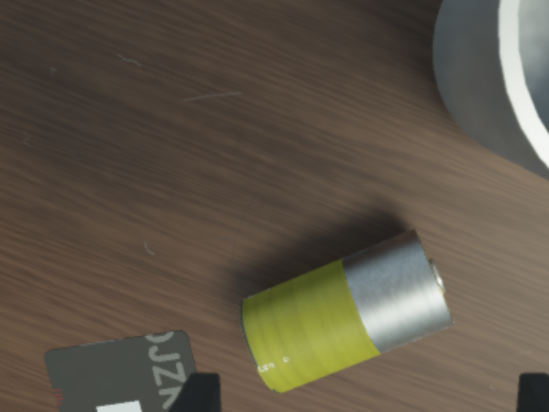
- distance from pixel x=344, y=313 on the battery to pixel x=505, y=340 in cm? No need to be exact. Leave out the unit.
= 7
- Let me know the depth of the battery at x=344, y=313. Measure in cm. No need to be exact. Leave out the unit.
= 19
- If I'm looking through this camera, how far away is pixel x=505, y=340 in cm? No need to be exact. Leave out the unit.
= 22
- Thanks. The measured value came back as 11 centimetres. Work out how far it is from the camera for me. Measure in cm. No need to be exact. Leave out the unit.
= 11
